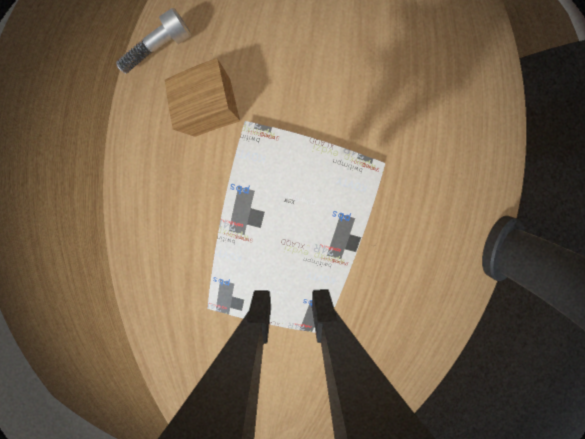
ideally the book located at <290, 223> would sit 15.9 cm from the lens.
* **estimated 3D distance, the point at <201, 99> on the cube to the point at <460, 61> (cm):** 27.8
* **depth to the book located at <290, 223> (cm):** 18.4
